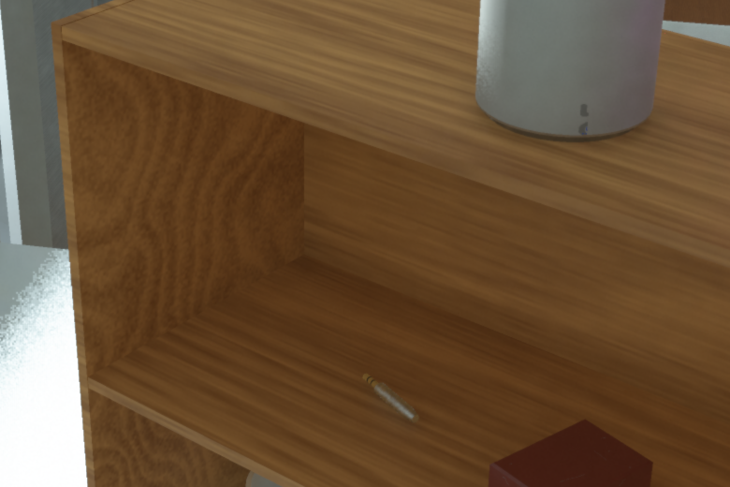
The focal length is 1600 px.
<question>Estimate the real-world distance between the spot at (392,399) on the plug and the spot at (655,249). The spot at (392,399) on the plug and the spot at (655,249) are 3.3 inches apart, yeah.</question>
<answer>3.3 inches</answer>
